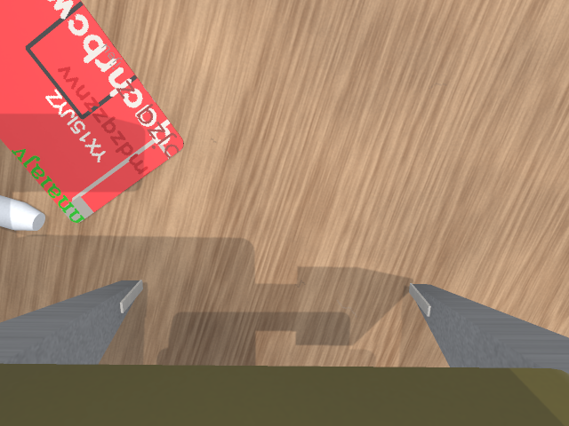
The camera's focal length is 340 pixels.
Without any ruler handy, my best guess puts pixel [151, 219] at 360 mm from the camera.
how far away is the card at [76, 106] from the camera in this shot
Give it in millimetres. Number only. 122
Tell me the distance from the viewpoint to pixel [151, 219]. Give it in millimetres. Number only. 133
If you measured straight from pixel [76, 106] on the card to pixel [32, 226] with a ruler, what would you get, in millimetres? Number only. 46
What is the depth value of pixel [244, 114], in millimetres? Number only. 124
